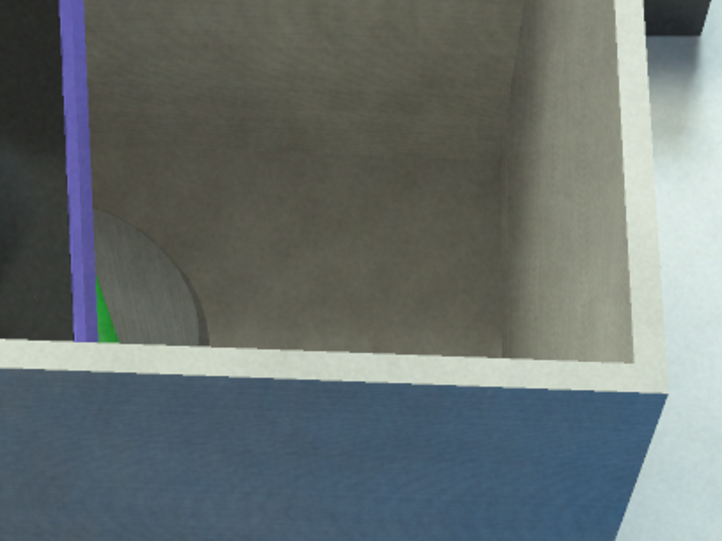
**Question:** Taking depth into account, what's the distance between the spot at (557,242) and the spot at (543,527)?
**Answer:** Around 87 millimeters

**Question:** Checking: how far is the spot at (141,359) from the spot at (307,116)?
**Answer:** Around 277 millimeters

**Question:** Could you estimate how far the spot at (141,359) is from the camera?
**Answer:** Around 266 millimeters

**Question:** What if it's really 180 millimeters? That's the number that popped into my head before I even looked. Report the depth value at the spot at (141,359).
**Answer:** Around 266 millimeters

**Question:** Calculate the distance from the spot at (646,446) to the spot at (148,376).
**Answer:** Around 80 millimeters

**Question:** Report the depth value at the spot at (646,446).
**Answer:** Around 280 millimeters

